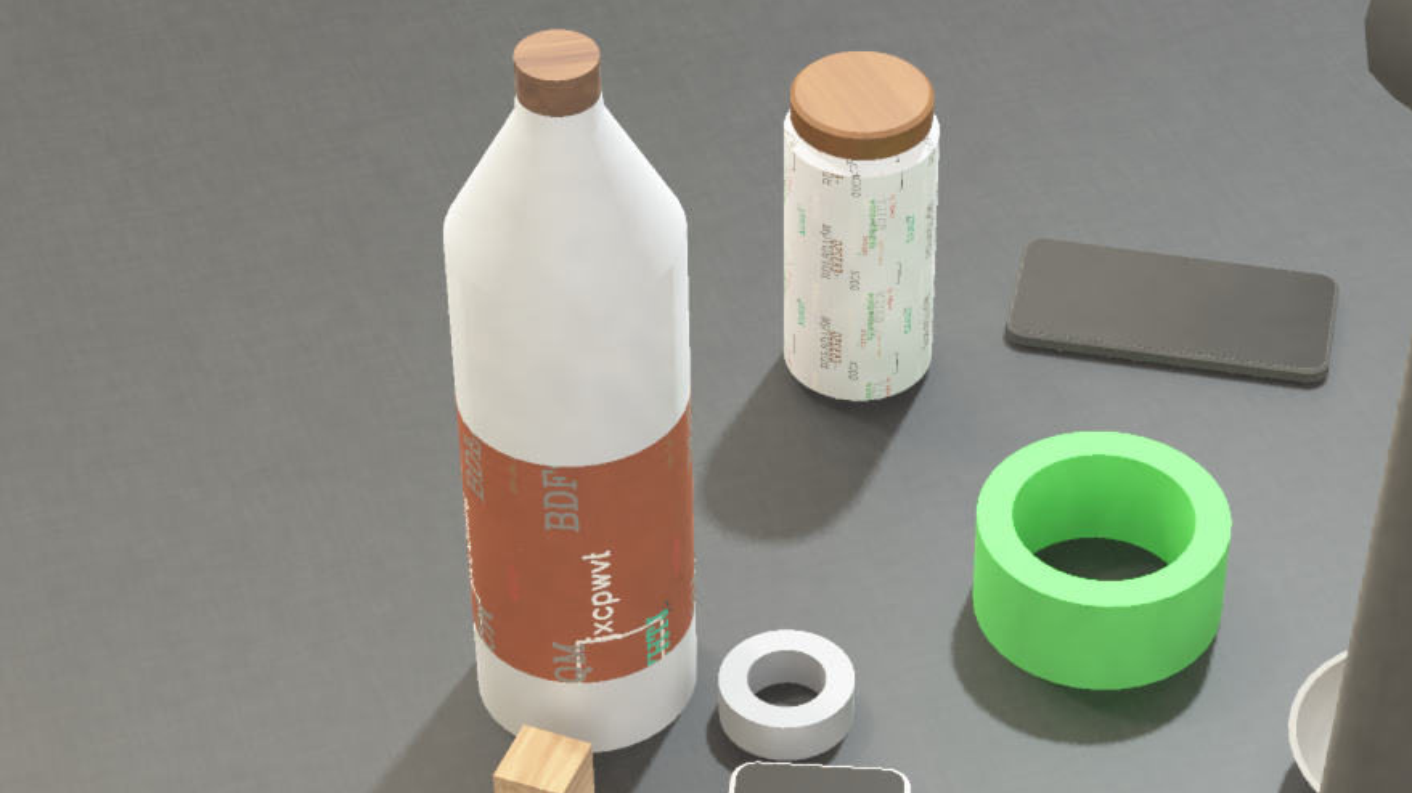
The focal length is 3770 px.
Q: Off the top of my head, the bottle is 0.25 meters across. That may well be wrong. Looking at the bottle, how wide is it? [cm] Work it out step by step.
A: Depth ≈ 140.1 cm
Edges: (455, 393), (690, 388)
Span in pixels = √((690 - 455)² + (393 - 388)²) = 235 px
Real span = depth · span in pixels / focal length = 140.1 · 235 / 3770 = 8.7 cm
